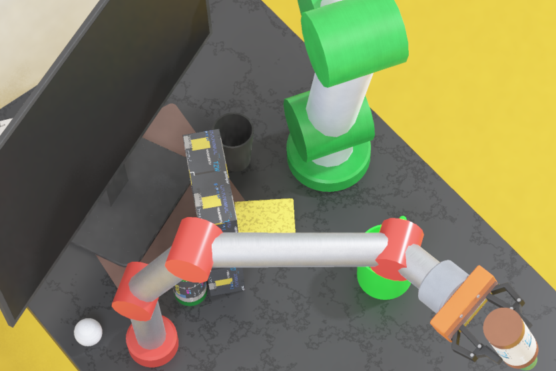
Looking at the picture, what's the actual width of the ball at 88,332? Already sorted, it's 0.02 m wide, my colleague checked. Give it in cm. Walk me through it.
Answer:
Physical size = 2.0 cm (given)
So the width is 2.0 cm.
